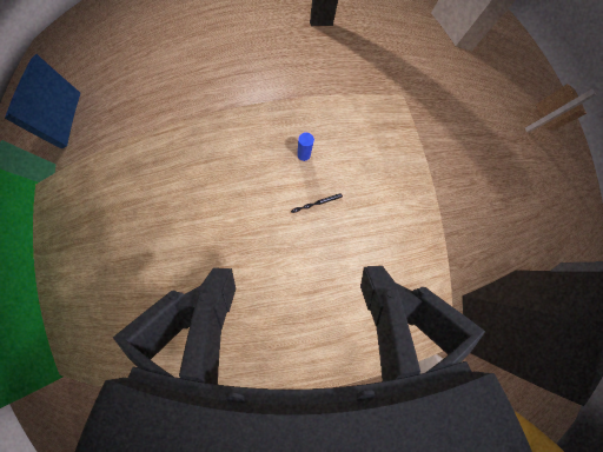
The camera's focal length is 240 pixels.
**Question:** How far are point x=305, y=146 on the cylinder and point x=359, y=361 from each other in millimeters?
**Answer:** 403 millimeters

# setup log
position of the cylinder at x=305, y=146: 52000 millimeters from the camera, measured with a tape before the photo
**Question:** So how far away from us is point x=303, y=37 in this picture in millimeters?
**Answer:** 1202 millimeters

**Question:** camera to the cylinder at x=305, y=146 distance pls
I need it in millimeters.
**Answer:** 52000 millimeters can't be right. It looks like about 363 millimeters.

